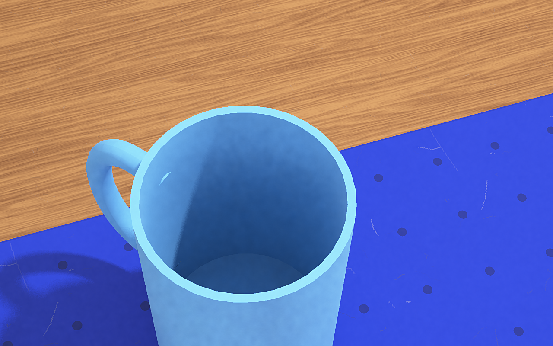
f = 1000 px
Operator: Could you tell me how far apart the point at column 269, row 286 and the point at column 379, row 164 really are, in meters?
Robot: approx. 0.084m
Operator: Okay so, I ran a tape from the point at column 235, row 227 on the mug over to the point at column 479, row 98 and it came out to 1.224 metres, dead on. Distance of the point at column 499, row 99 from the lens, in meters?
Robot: approx. 1.594m
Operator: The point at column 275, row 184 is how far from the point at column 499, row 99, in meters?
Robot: approx. 1.258m
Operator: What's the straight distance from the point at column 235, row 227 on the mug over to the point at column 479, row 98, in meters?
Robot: 1.224m
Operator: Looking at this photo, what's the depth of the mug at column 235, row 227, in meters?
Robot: approx. 0.427m
